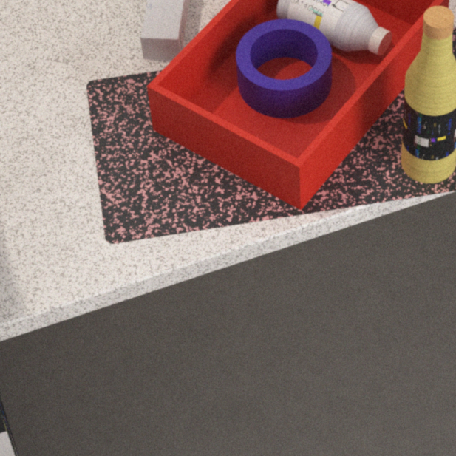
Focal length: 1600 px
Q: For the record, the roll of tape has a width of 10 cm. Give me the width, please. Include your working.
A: Actual size = 10.0 cm (your figure)
Answer: 10.0 cm
